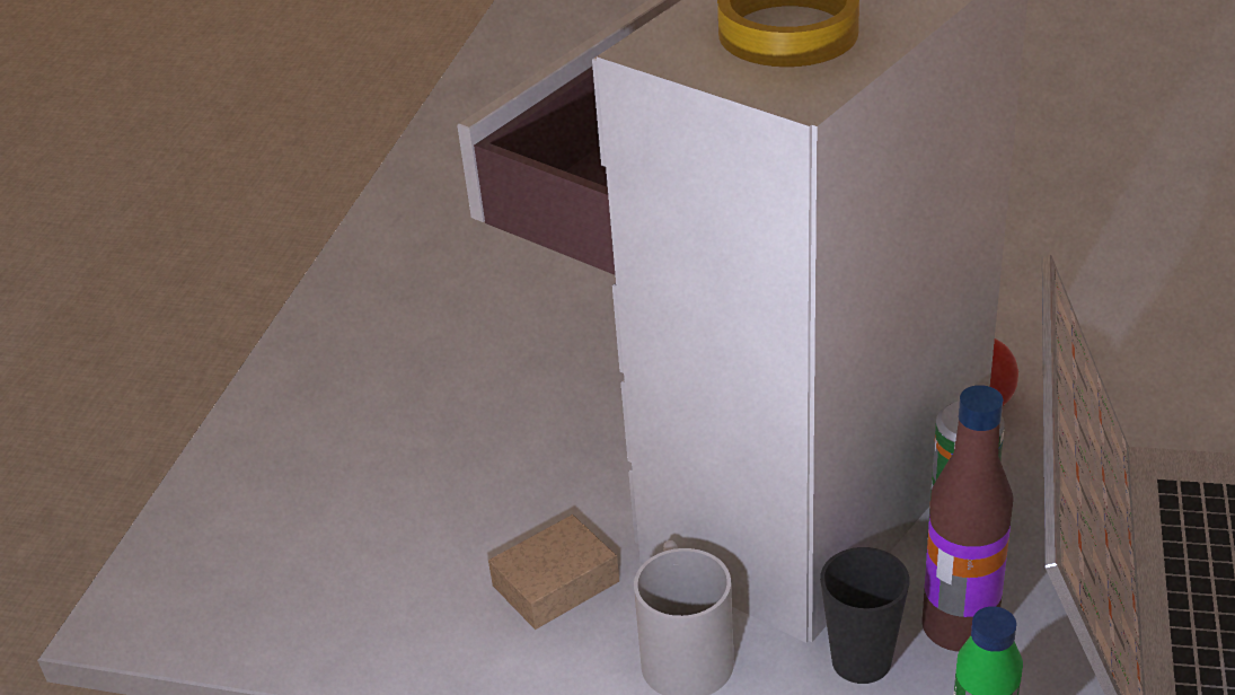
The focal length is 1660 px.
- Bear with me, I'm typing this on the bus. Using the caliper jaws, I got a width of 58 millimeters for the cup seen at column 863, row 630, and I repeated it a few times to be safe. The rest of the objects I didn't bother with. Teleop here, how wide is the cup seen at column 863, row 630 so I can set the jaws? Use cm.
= 5.8
